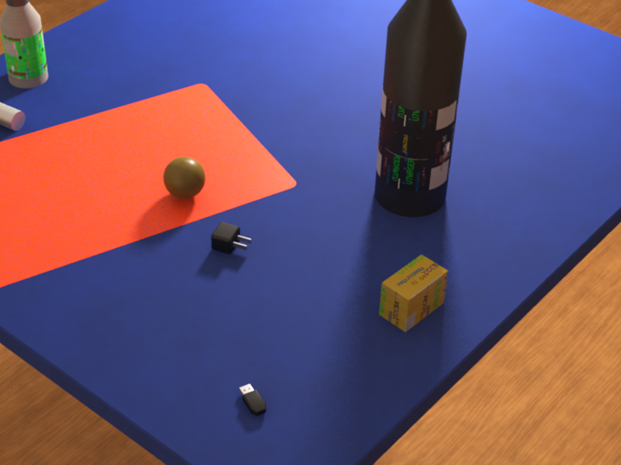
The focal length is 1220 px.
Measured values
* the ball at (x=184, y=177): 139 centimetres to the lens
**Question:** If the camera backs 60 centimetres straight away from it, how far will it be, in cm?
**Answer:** 199 centimetres

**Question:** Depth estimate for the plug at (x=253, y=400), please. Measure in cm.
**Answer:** 117 centimetres

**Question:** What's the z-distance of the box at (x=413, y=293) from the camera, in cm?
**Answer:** 124 centimetres

